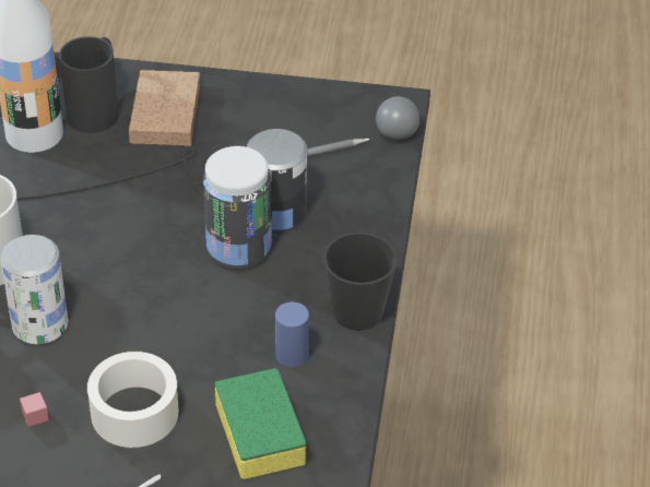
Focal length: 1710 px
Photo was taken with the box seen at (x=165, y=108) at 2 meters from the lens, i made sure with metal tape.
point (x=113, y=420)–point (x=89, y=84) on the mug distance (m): 0.47
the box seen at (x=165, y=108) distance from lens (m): 2
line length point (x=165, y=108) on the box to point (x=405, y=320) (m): 0.75
